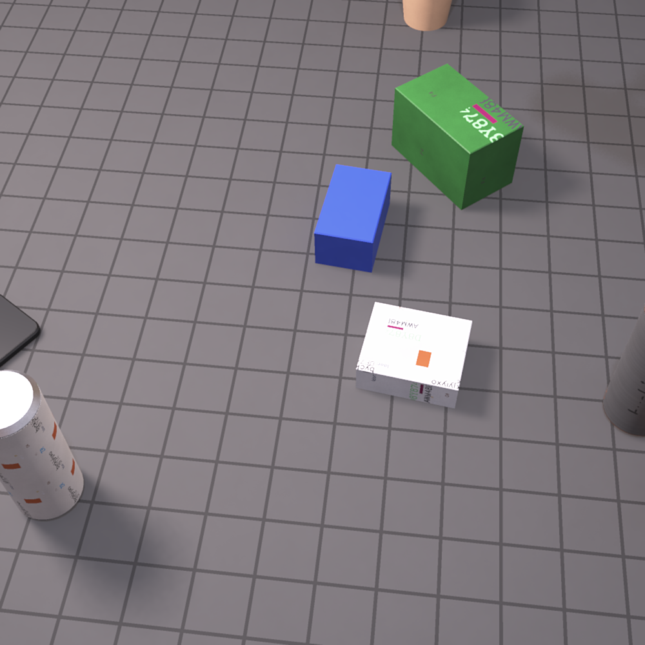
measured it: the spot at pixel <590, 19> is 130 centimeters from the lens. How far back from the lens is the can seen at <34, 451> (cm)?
Roughly 75.8 centimeters.
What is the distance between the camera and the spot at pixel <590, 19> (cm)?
130 centimeters.
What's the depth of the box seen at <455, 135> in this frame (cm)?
Roughly 102.4 centimeters.
